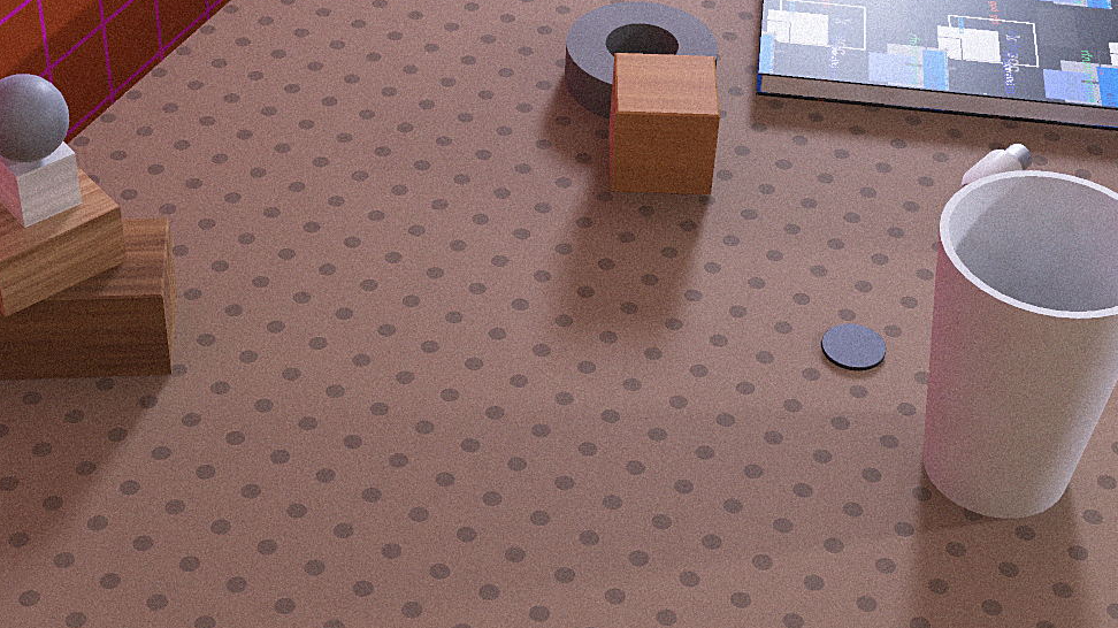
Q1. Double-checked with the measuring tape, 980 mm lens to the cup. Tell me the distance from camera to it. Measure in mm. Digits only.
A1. 980

